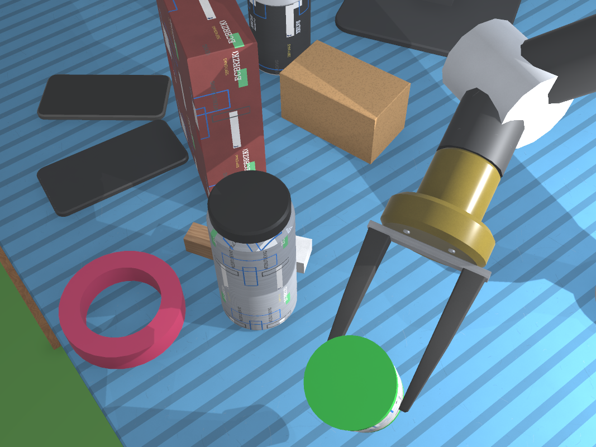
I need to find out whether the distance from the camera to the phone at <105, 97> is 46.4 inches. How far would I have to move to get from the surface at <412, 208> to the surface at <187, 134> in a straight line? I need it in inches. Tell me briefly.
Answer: Straight-line distance, the surface at <412, 208> to the surface at <187, 134>: 14.4 inches.
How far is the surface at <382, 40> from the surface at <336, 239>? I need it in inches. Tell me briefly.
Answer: From the surface at <382, 40> to the surface at <336, 239> it is 12.5 inches.
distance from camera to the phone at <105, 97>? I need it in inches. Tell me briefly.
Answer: Along the camera's viewing axis, the phone at <105, 97> is 33.9 inches out.
